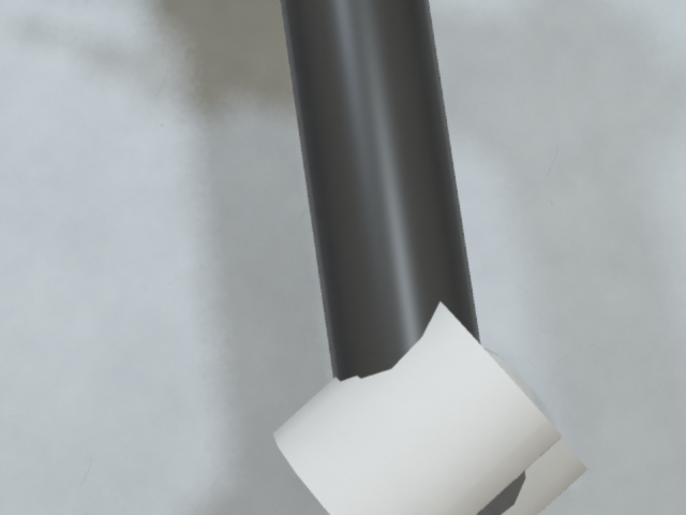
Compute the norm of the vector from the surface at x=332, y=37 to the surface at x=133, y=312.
40.1 cm
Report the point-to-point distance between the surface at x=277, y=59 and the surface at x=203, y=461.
25.6 cm
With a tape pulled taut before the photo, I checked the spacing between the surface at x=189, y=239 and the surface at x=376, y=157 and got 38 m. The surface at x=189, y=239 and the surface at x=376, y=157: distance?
About 38.4 cm, going by the photo. Is 38 m a typo?
